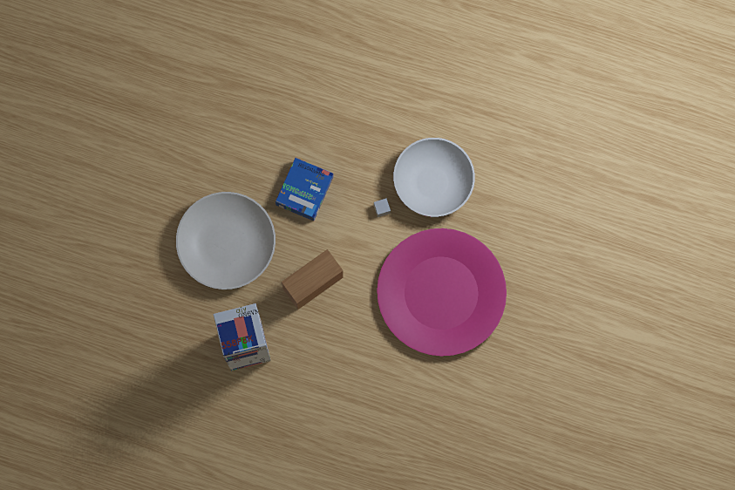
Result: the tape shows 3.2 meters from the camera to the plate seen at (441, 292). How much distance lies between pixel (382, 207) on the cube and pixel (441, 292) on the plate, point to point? 0.21 meters
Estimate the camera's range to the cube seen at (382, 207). 3.21 meters
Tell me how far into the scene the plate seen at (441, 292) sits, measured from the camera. 3.2 meters
